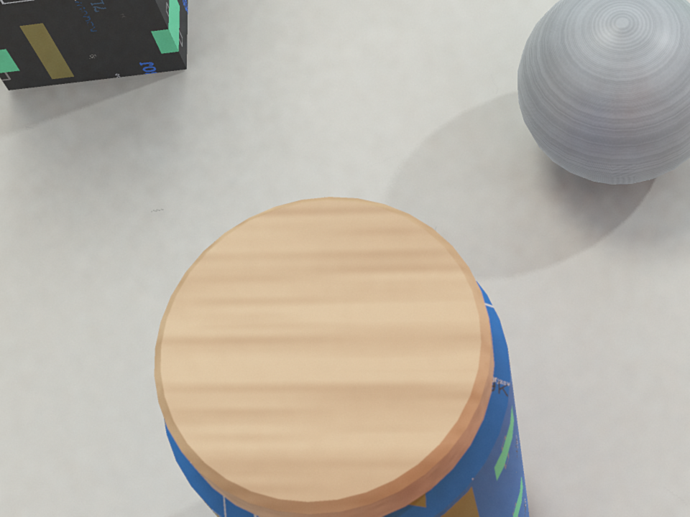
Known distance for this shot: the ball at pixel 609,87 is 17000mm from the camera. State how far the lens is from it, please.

About 426mm, going by the photo. Is 17000mm a typo?

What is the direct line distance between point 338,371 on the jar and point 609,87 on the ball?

Approximately 170mm.

